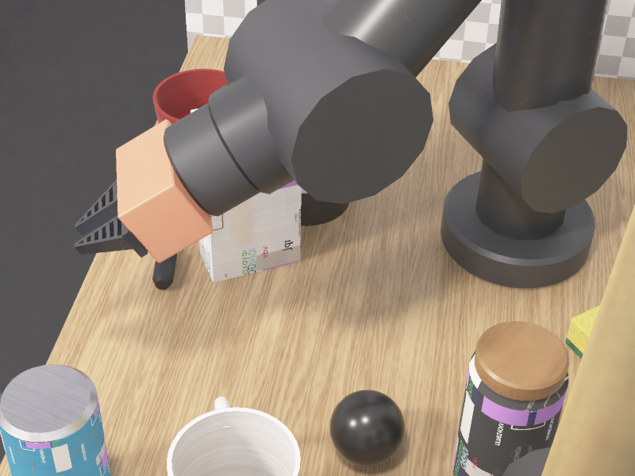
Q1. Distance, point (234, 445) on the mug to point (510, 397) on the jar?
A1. 19.4 cm.

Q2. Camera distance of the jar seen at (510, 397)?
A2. 73.6 cm.

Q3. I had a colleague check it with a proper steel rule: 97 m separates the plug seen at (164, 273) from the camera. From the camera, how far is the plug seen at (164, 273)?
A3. It looks closer to 97.3 cm, so I'd double-check that 97 m.

